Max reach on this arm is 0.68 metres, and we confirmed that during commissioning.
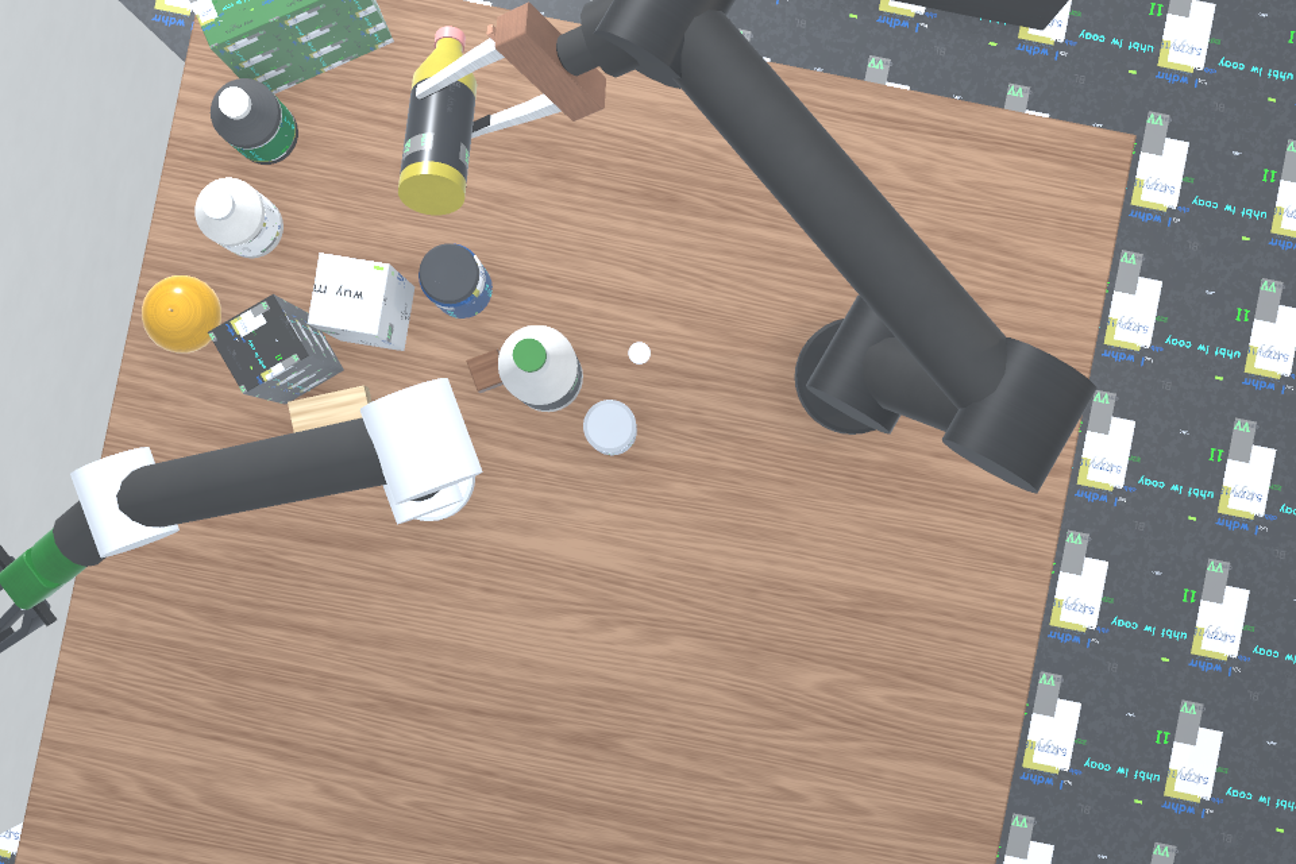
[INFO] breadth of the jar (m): 0.06
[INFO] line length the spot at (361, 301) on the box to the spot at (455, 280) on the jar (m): 0.1
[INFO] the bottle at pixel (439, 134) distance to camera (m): 1.64
